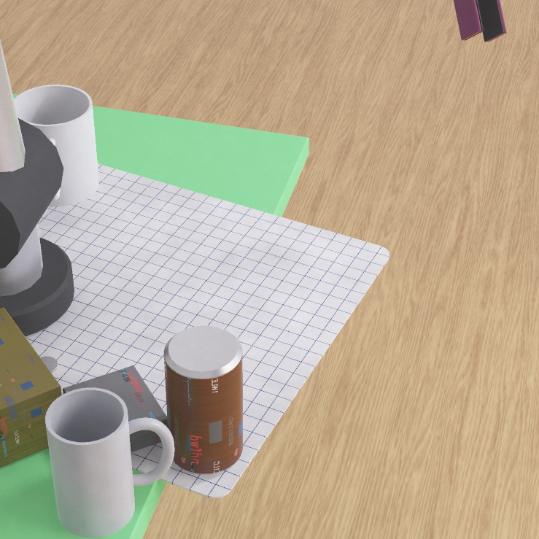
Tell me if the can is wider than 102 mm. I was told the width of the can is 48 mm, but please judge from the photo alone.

no

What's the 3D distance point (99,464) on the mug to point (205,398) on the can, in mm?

104 mm

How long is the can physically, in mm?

133 mm

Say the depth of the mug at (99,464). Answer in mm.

1032 mm

